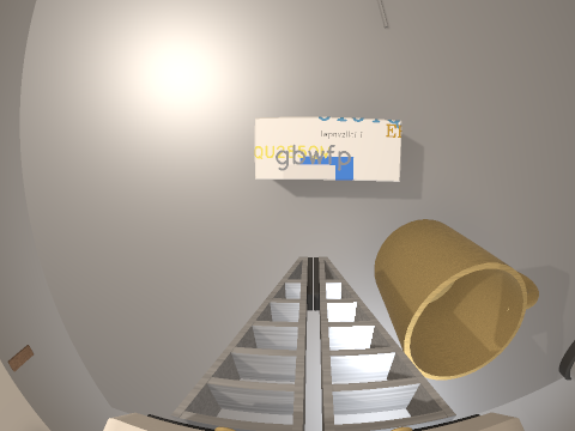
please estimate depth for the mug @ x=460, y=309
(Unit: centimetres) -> 16.4 cm
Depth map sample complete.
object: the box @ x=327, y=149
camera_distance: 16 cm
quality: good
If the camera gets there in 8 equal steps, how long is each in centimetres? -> 2 cm
